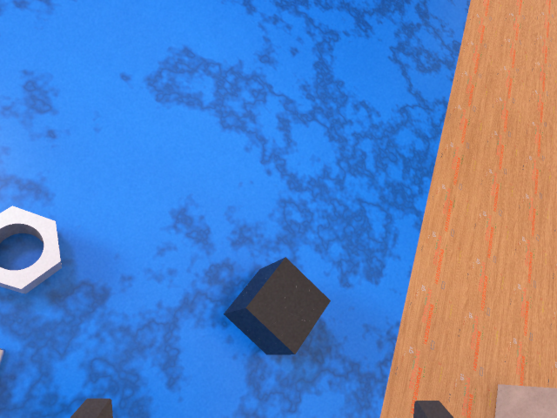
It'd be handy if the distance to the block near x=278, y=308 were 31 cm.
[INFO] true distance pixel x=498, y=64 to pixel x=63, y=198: 243.6 cm
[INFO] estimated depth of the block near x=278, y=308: 23.9 cm
